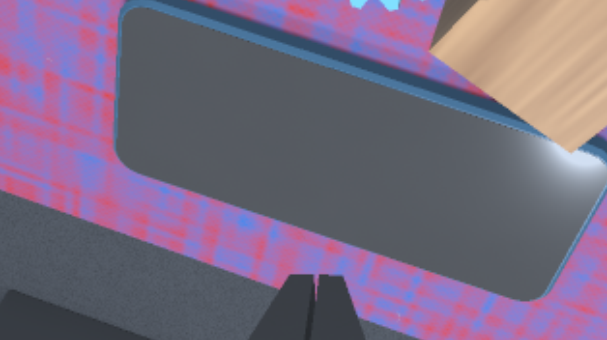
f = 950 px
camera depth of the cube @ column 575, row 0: 19.6 cm
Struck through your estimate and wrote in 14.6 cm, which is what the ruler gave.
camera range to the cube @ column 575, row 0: 14.6 cm
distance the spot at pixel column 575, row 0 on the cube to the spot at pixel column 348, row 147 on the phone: 8.1 cm
